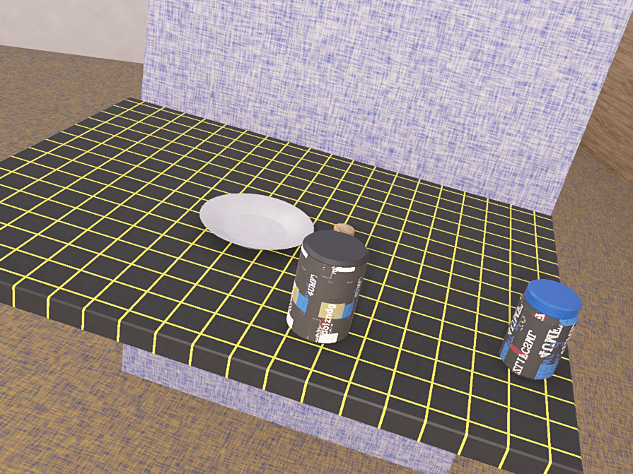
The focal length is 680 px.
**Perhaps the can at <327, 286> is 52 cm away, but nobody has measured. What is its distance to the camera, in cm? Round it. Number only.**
73

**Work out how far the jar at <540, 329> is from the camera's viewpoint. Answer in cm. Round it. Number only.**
75

